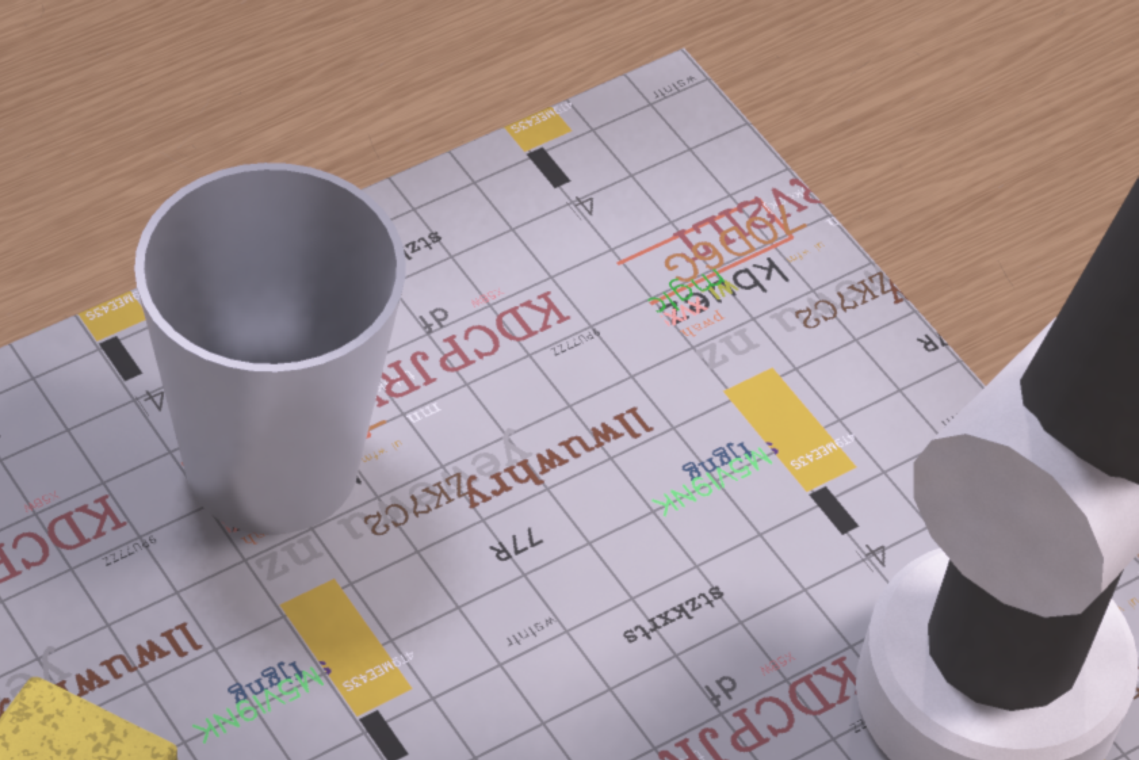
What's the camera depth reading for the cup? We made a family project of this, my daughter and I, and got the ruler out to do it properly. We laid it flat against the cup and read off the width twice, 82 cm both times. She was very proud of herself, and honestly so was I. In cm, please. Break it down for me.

82 cm can't be right, so I'll go by the picture.
Physical size ≈ 8.2 cm
Endpoints: (145, 317), (381, 374)
Size in pixels = √((381 - 145)² + (374 - 317)²) = 243 px
Focal length ≈ 2950 px
Distance = focal length · physical size / size in pixels = 2950 · 8.2 / 243 = 99.5 cm
